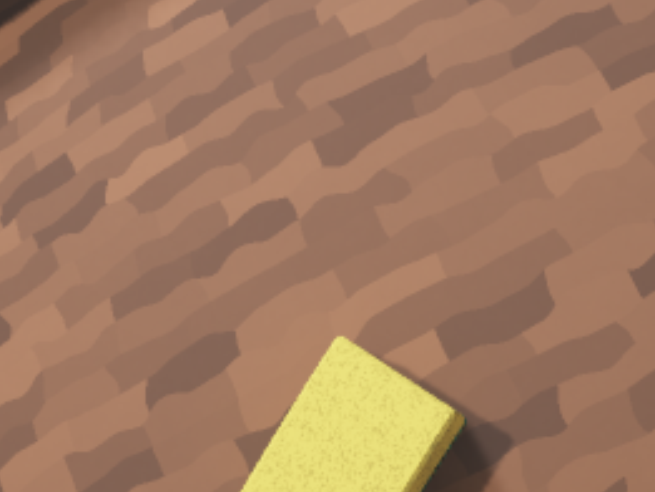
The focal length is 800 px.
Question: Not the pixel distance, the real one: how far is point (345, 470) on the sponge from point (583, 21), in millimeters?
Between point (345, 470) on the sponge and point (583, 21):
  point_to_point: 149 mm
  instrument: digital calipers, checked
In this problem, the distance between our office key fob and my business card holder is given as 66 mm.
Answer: I get 149 mm.

